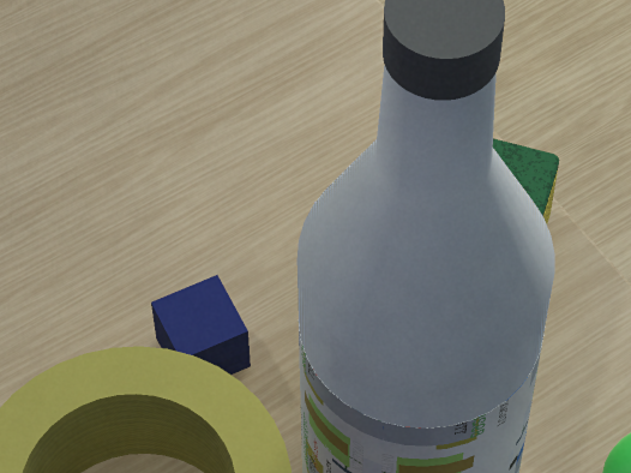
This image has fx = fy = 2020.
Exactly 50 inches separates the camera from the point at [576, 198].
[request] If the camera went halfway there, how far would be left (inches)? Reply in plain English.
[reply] That would be 25 inches.
